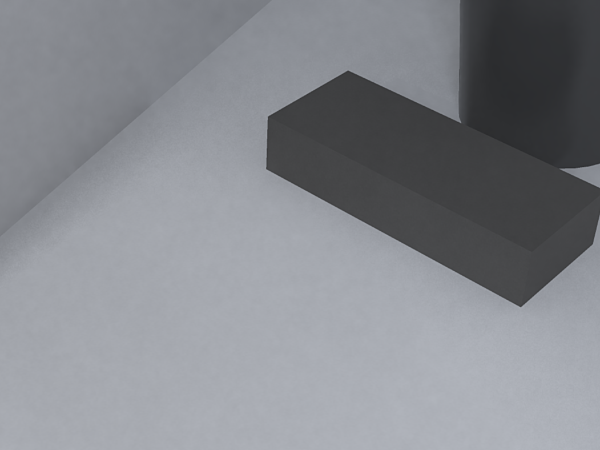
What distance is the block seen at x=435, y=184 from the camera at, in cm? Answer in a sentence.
The block seen at x=435, y=184 is at a depth of 35cm.
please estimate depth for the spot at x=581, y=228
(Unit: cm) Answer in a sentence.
The z-distance from the camera to the spot at x=581, y=228 is 35cm.
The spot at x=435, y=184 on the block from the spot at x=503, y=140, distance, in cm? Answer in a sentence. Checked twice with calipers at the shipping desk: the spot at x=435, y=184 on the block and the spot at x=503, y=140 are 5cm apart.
A straight line from the spot at x=435, y=184 on the block to the spot at x=503, y=140 would be 5cm long.
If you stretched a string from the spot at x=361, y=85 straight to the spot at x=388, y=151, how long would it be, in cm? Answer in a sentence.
The straight-line distance between the spot at x=361, y=85 and the spot at x=388, y=151 is 4cm.
